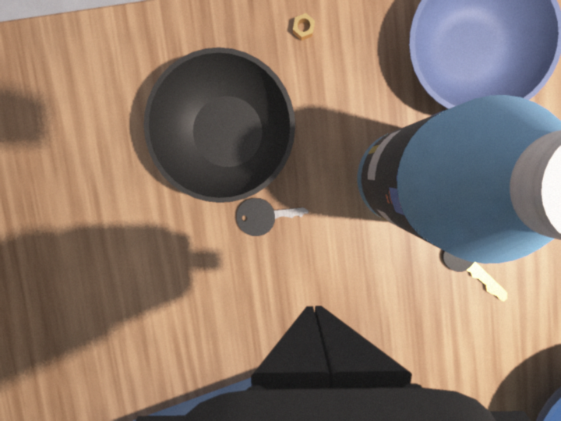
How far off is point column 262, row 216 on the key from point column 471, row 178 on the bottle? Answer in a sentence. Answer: As the crow flies, point column 471, row 178 on the bottle to point column 262, row 216 on the key is 15.3 centimeters.
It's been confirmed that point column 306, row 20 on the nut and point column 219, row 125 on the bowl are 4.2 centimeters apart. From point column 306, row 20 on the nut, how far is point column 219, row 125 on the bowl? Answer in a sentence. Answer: Measured point to point, point column 306, row 20 on the nut and point column 219, row 125 on the bowl are 4.2 centimeters apart.
